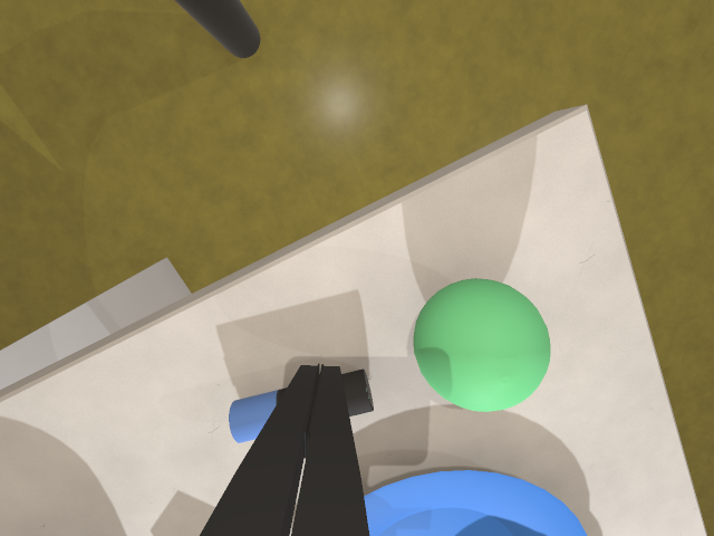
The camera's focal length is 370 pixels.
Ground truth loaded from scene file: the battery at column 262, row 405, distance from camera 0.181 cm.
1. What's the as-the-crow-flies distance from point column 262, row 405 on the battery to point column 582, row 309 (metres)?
~0.17 m.
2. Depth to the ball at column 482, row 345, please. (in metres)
~0.134 m.
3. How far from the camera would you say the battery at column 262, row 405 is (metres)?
Roughly 0.181 m. The 0.181 cm figure must have the wrong number or unit.
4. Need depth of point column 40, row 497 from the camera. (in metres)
~0.212 m.
